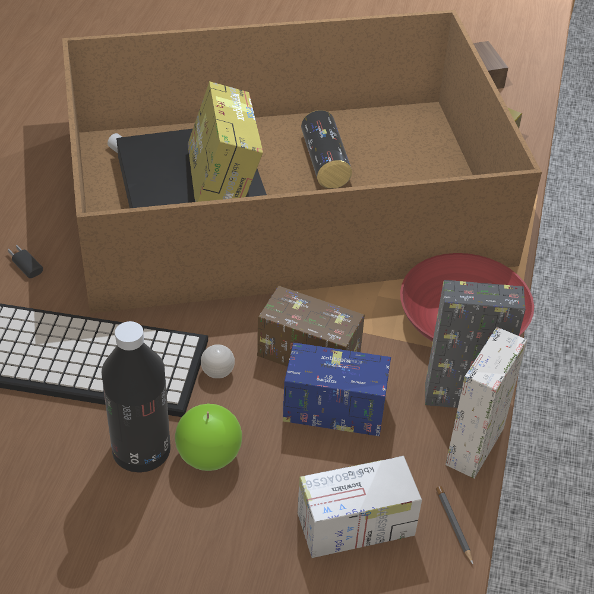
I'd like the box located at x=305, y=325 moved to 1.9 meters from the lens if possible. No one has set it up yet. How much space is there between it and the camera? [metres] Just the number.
1.39
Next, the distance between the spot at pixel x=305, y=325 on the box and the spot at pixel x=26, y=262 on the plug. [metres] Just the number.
0.42
